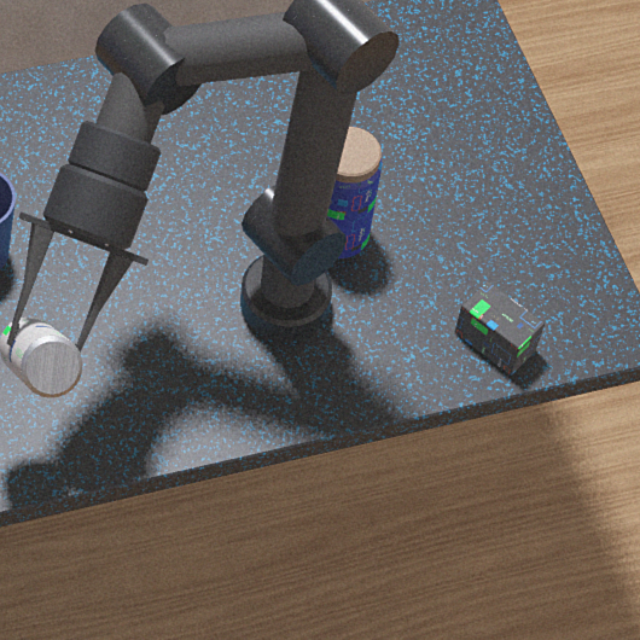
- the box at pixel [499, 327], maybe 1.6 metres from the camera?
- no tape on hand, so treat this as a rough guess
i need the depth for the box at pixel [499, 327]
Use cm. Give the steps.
Real size ≈ 8.1 cm
Endpoints: (466, 302), (533, 353)
Size in the image = √((533 - 466)² + (353 - 302)²) = 84 px
Focal length ≈ 1960 px
Depth = focal length · real size / size in the image = 1960 · 8.1 / 84 = 189.0 cm
